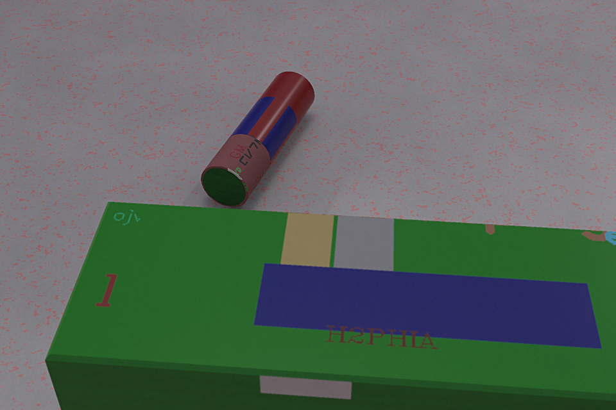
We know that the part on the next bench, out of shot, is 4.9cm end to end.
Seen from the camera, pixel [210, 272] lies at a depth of 15.7cm.
